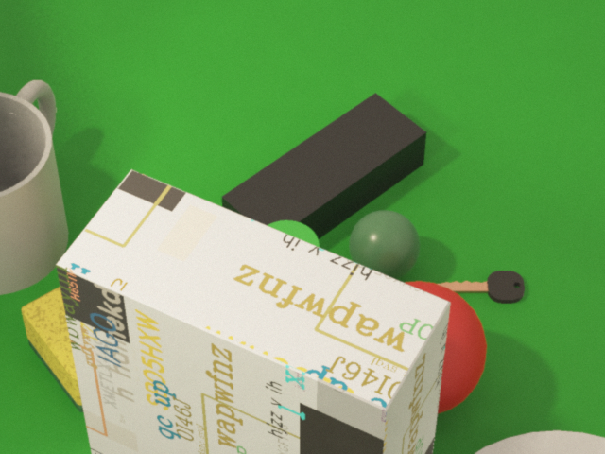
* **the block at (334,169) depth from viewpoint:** 93.8 centimeters
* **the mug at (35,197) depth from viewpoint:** 87.6 centimeters
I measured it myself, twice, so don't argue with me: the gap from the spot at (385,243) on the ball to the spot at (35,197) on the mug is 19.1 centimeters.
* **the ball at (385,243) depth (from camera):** 89.6 centimeters
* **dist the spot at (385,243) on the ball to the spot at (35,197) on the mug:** 19.1 centimeters
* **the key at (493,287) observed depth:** 91.9 centimeters
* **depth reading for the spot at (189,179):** 97.4 centimeters
